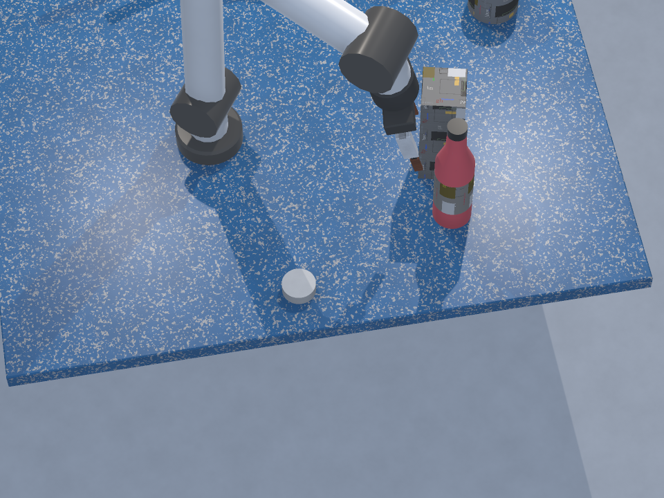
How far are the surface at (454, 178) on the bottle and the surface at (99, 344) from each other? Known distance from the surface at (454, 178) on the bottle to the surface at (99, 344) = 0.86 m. 0.86 m
